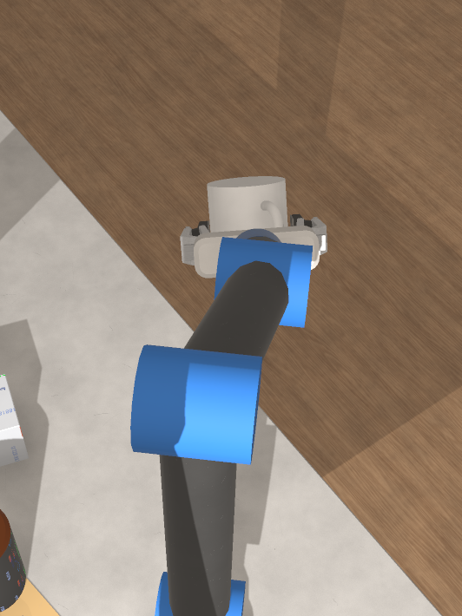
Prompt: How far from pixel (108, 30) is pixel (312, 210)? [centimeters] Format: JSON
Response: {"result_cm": 80.3}

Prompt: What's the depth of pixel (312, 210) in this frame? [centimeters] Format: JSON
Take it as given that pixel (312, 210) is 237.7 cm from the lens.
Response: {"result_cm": 237.7}

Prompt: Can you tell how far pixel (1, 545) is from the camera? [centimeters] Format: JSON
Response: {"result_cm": 95.7}

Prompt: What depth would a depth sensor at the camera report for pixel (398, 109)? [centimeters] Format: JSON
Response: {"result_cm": 259}

